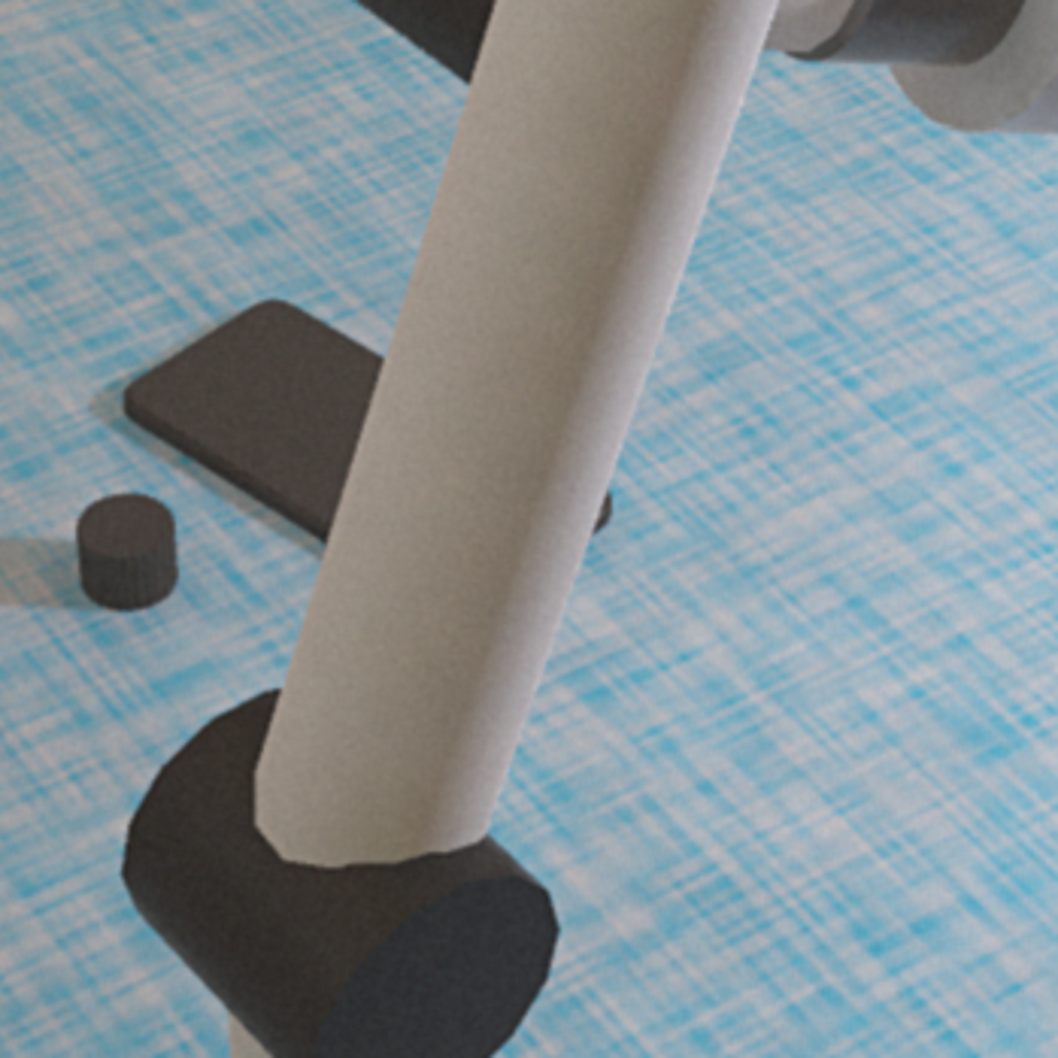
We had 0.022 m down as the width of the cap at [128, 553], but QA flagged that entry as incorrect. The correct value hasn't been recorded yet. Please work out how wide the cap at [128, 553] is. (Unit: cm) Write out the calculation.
Depth ≈ 102.1 cm
Endpoints: (81, 555), (174, 548)
Apparent size = √((174 − 81)² + (555 − 548)²) = 93 px
Focal length ≈ 3450 px
Physical size = depth × apparent size ÷ focal length = 102.1 × 93 ÷ 3450 = 2.8 cm
